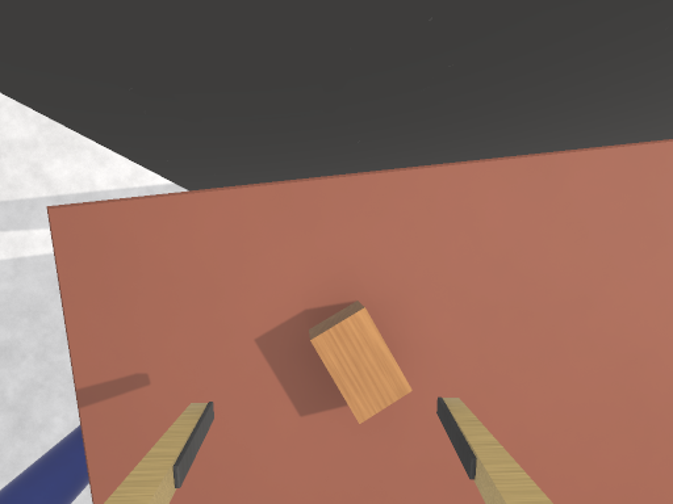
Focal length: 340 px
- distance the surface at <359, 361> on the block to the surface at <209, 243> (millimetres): 110
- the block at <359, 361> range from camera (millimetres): 187
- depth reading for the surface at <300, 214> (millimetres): 205
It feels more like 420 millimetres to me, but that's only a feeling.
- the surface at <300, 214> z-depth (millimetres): 205
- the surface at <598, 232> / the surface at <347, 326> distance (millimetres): 184
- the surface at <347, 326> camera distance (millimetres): 186
